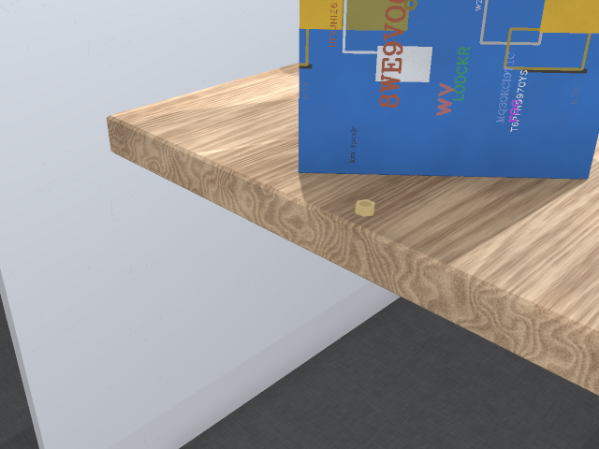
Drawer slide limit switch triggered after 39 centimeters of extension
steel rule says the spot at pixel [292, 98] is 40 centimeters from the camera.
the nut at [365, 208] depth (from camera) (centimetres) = 27
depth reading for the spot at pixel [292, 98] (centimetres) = 40
